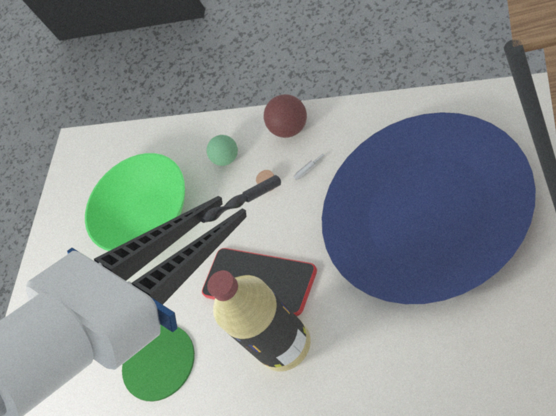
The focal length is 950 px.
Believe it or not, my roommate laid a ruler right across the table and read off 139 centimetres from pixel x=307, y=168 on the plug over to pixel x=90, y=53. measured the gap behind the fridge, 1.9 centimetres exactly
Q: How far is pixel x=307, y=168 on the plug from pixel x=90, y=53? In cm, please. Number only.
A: 139
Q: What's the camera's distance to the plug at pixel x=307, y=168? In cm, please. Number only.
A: 105
